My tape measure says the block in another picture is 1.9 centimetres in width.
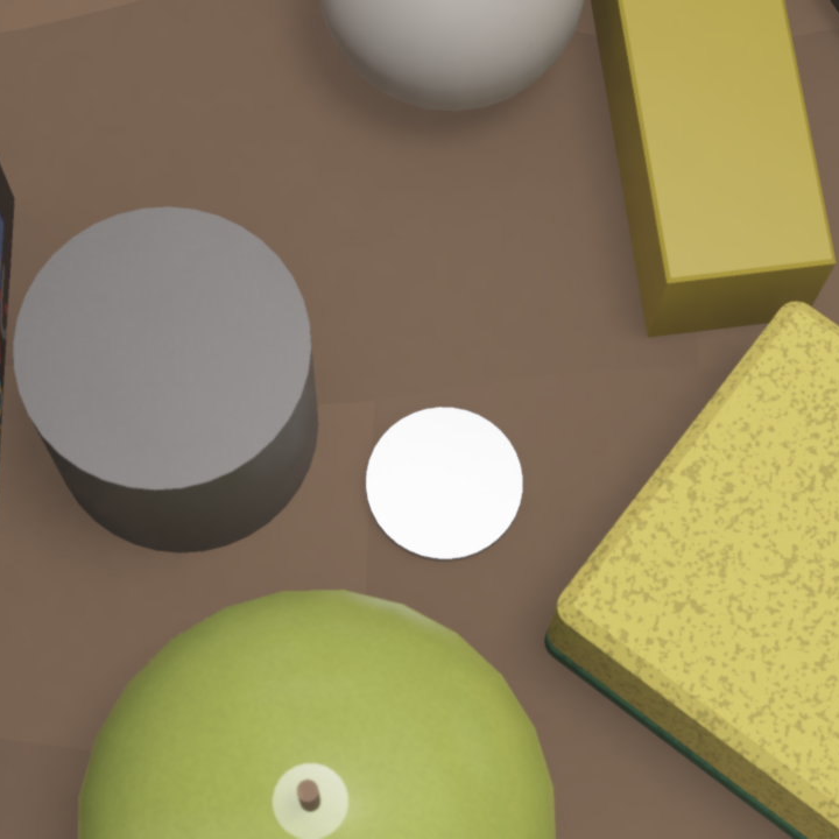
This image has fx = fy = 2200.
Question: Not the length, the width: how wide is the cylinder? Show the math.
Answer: Depth ≈ 28.9 cm
Edges: (20, 394), (312, 366)
Apparent size = √((312 - 20)² + (394 - 366)²) = 293 px
Real size = depth × apparent size / focal length = 28.9 × 293 / 2200 = 3.8 cm
